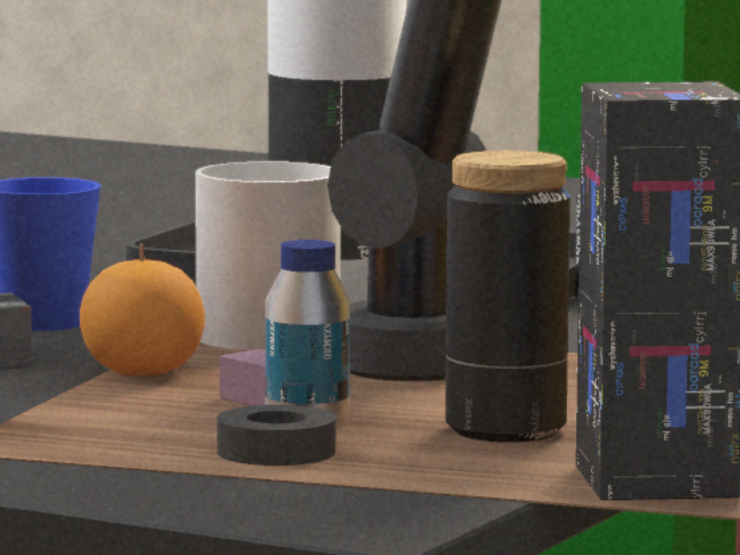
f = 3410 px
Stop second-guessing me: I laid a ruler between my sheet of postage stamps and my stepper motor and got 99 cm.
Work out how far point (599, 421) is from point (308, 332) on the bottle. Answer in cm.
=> 21 cm
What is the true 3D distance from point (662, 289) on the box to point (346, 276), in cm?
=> 51 cm
